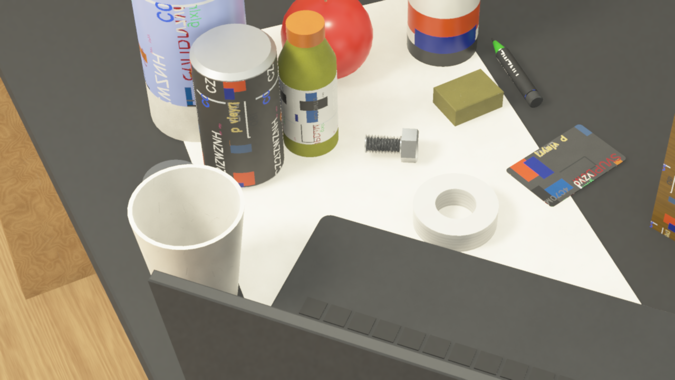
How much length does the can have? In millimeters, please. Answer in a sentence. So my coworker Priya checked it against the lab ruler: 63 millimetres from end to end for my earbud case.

The longest visible dimension of the can is 133 mm.

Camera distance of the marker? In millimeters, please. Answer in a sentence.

The marker has a depth from the camera of 1128 mm.

